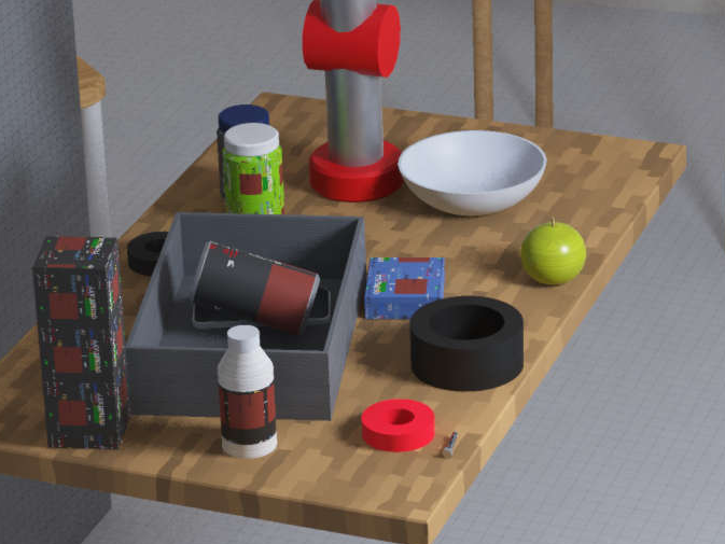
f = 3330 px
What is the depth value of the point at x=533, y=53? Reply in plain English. Maybe 5.62 m.
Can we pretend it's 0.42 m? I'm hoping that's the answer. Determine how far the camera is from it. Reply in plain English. It's roughly 5.62 m from the lens.
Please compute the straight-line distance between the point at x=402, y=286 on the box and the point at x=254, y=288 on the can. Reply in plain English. roughly 0.17 m
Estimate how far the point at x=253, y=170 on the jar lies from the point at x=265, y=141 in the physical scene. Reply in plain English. Just about 0.03 m.
